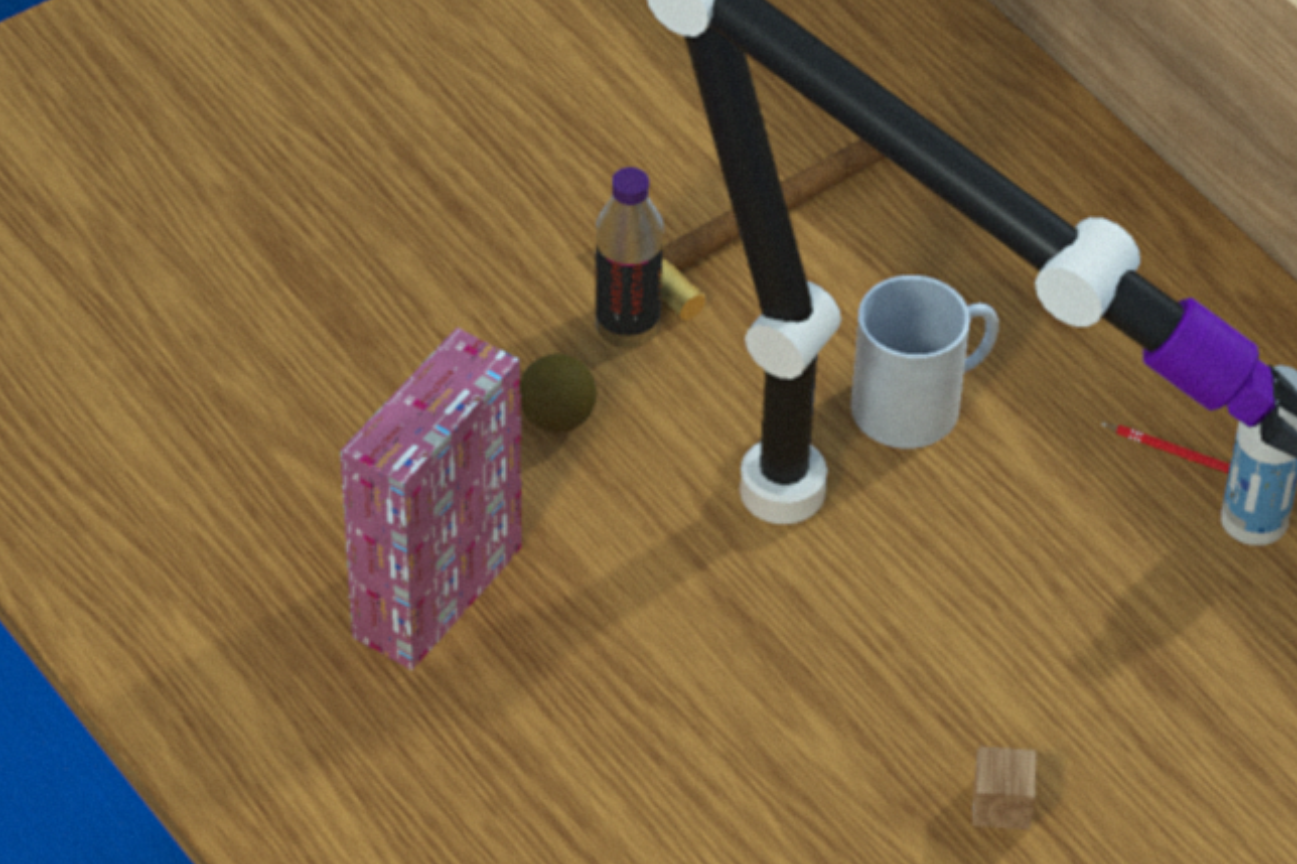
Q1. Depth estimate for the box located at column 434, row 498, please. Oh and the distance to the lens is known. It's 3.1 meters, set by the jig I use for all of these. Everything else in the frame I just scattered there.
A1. The camera is 3.1 meters from the box located at column 434, row 498.

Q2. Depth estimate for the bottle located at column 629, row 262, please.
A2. 3.4 meters from the camera.

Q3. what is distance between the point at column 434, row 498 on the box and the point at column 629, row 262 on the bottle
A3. 0.4 meters

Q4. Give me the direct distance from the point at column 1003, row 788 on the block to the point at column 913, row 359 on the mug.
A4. 0.4 meters

